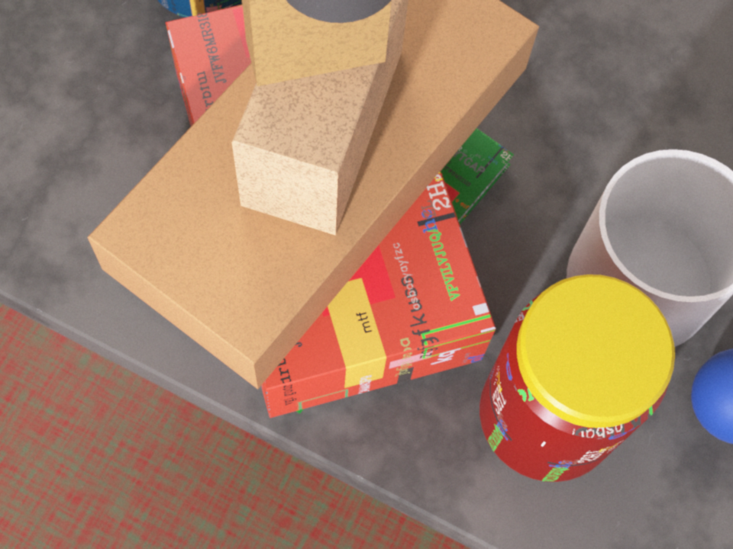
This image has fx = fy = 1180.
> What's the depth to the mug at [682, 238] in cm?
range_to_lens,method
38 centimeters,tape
38 centimeters.
